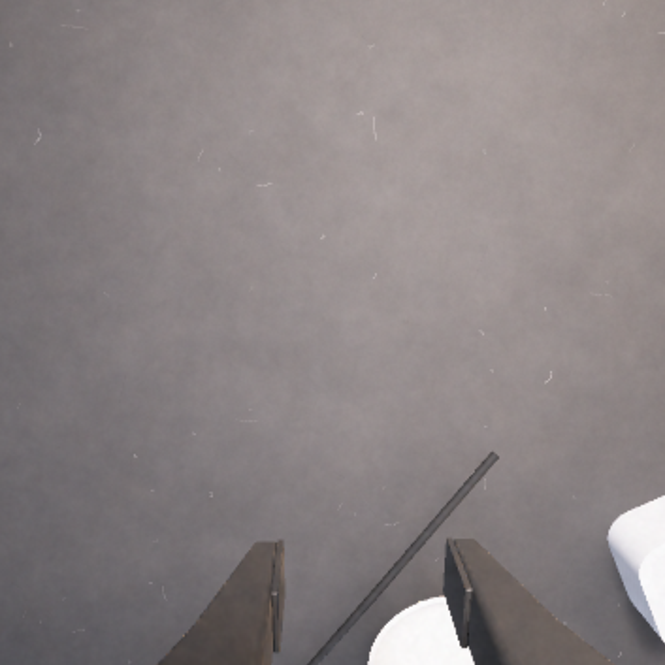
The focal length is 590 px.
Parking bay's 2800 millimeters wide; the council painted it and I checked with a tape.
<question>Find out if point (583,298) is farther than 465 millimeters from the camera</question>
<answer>No.</answer>
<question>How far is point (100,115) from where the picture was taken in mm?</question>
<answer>274 millimeters.</answer>
